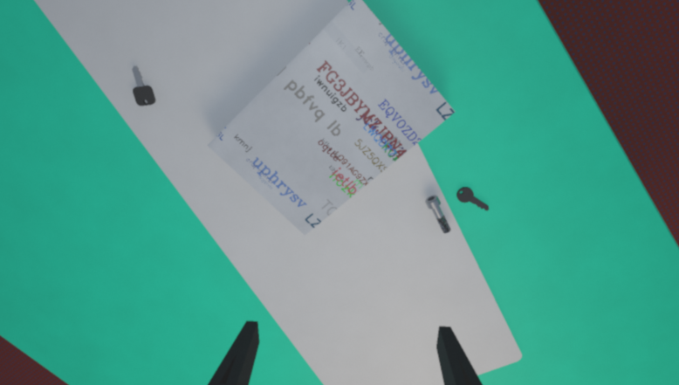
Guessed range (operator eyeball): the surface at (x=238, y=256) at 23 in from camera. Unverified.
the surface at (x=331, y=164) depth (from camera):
17 in
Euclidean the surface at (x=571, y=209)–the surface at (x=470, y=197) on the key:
5 in
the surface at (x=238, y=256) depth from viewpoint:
21 in
